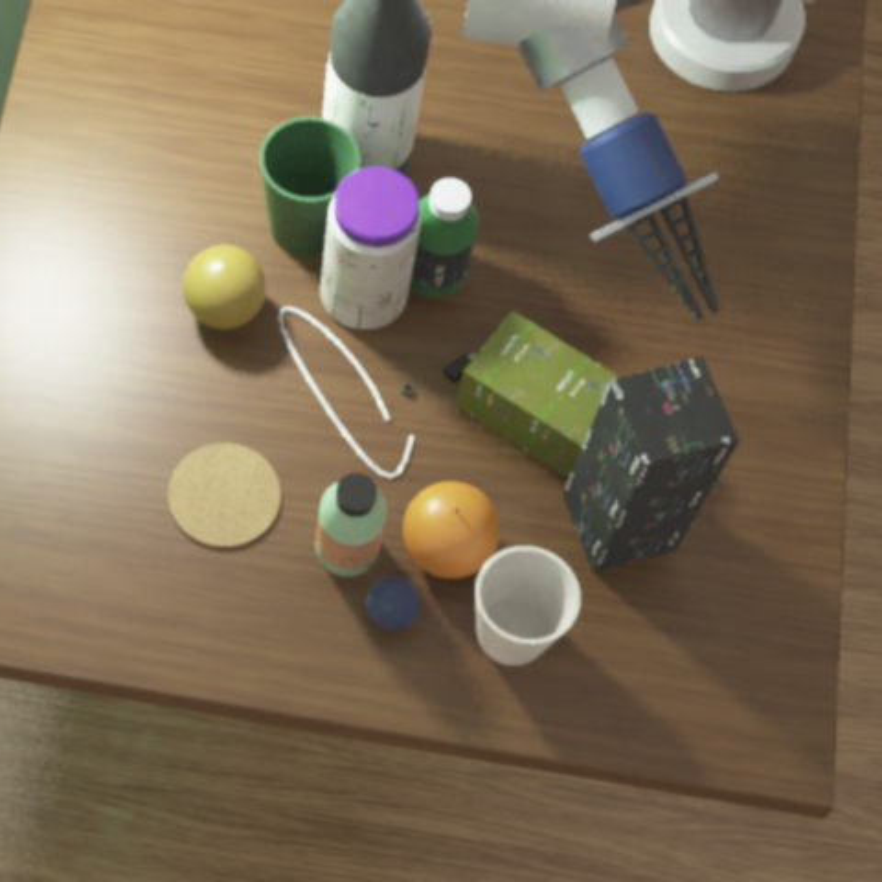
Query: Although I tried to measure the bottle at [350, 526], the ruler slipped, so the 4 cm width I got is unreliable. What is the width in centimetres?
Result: 5
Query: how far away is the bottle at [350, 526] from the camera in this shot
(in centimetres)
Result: 144
